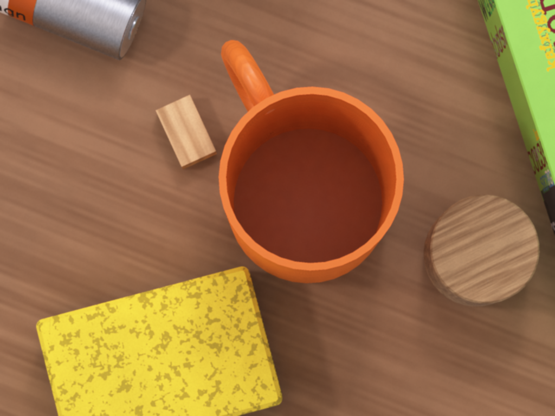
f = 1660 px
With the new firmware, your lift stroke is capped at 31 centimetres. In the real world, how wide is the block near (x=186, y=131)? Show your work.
Depth ~ 77.4 cm
Edge pixels: (169, 139), (203, 124)
Size in pixels = sqrt((203 - 169)**2 + (139 - 124)**2) = 37 px
Actual size = depth * size in pixels / focal length = 77.4 * 37 / 1660 = 1.7 cm
